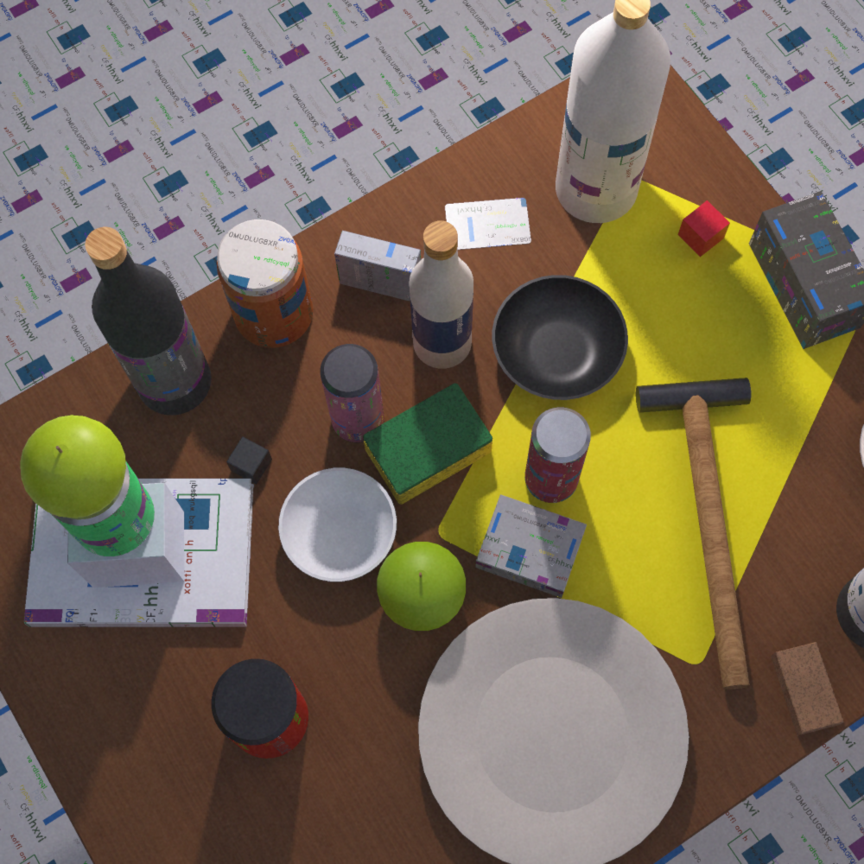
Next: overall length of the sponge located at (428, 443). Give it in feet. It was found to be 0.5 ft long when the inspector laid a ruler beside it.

0.5 ft

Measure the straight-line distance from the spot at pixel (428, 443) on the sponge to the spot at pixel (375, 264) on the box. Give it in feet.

about 0.8 ft

